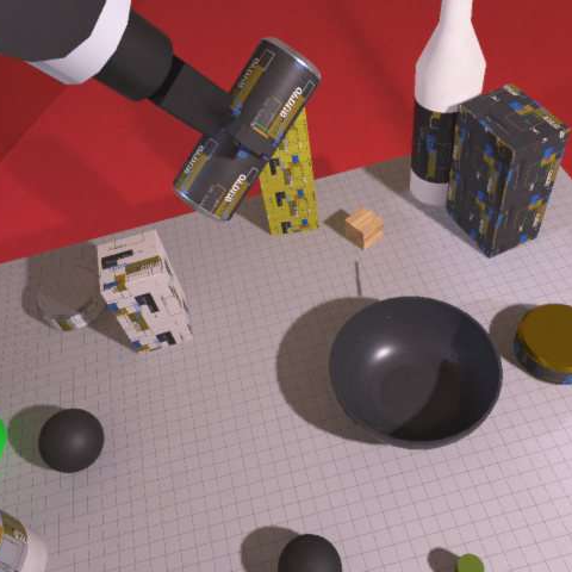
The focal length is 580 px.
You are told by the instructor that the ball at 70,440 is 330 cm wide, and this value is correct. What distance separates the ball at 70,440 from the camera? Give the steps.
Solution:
330 cm can't be right, so I'll go by the picture.
Physical size ≈ 6.3 cm
Endpoints: (38, 440), (103, 440)
Size in pixels = 103 − 38 = 65 px
Distance from the camera = focal length × physical size ÷ size in pixels = 580 × 6.3 ÷ 65 = 56.2 cm
